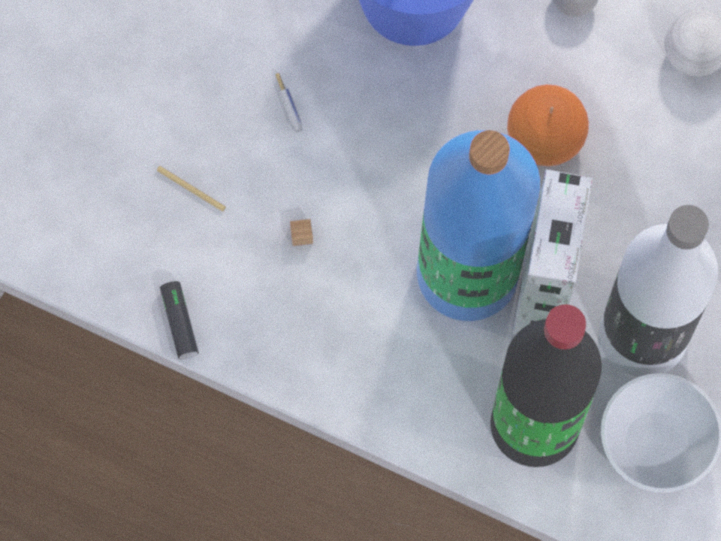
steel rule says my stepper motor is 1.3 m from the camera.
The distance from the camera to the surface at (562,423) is 2.2 m.
